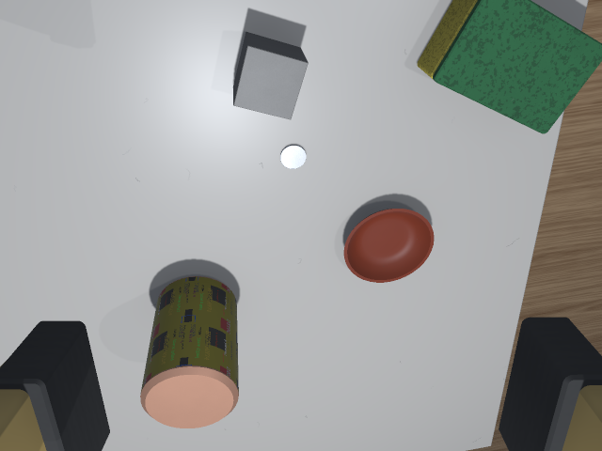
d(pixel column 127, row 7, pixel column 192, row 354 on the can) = 24 centimetres.
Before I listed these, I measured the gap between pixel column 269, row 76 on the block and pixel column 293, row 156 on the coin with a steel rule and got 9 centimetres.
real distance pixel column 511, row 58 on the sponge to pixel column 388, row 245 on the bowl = 20 centimetres.
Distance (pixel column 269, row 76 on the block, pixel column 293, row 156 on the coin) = 9 centimetres.
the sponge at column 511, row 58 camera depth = 33 centimetres.
